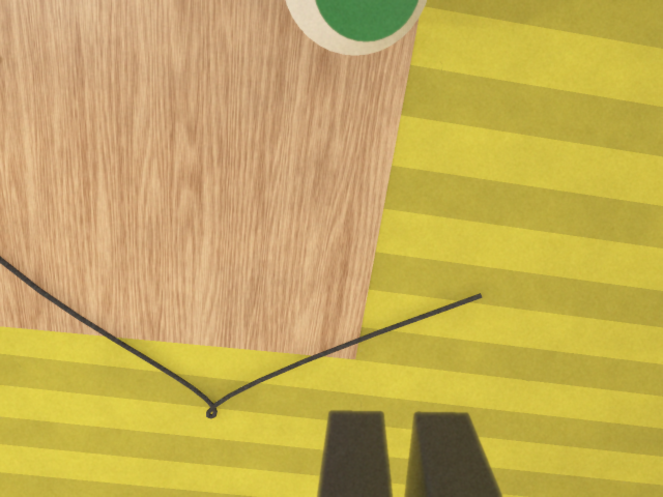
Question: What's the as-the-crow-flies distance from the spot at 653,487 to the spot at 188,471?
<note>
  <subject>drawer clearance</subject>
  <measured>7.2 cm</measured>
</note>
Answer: Just about 38.4 cm.

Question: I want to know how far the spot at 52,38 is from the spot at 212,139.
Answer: My estimate is 9.9 cm.

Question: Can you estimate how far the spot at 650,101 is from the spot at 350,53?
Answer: It's about 22 cm.

